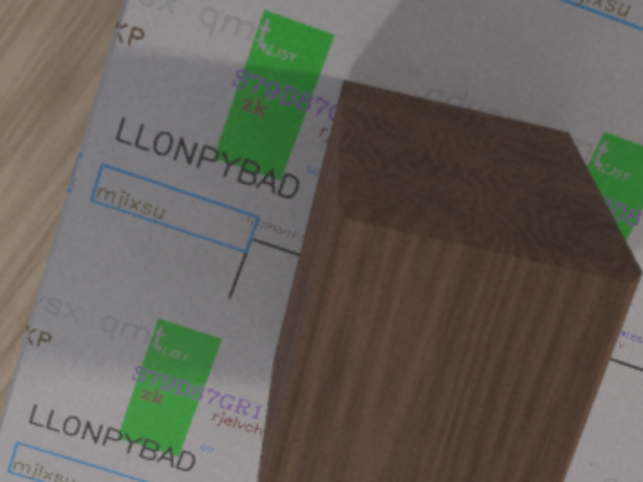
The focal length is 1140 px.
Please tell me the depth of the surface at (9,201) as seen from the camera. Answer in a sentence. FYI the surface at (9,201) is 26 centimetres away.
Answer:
You said it's 26 centimetres.
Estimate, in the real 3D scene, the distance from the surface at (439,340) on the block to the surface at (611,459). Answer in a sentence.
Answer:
It comes to 10.2 centimetres.
